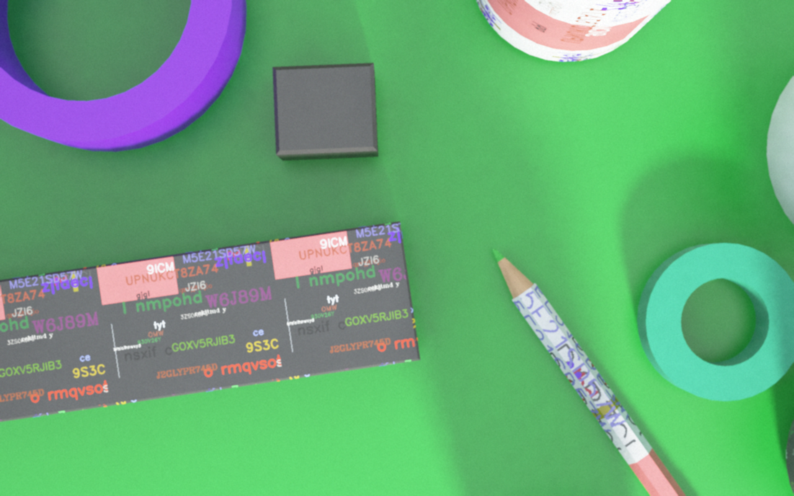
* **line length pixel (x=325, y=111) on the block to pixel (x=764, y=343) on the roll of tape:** 17.9 centimetres
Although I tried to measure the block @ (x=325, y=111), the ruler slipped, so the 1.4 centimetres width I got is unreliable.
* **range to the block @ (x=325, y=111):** 50.6 centimetres
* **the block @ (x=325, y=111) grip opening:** 3.6 centimetres
